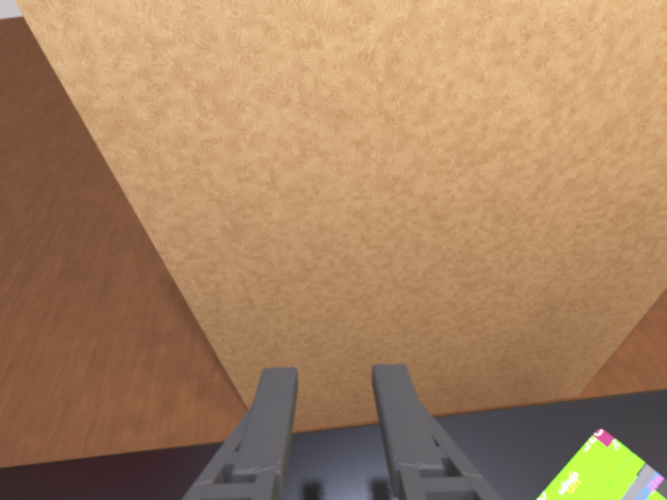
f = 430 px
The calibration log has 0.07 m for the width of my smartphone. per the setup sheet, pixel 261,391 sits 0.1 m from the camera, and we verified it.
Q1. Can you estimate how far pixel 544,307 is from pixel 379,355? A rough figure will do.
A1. 0.32 m

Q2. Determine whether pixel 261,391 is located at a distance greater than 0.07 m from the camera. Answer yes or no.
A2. yes

